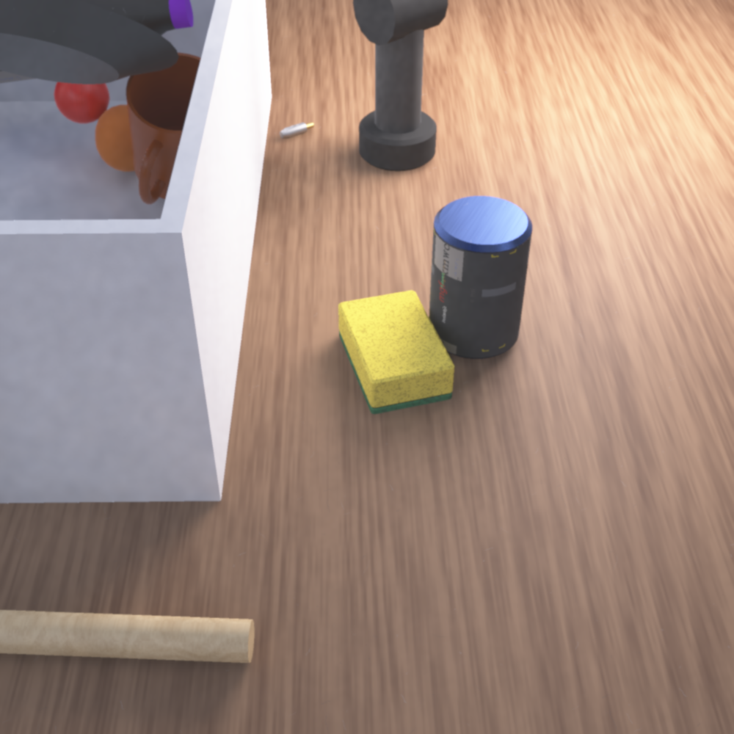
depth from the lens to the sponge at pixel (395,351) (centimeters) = 76
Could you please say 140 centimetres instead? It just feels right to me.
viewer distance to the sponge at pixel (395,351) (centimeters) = 76
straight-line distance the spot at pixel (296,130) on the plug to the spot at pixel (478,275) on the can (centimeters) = 40
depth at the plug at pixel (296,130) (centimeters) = 107
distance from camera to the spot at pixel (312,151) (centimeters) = 105
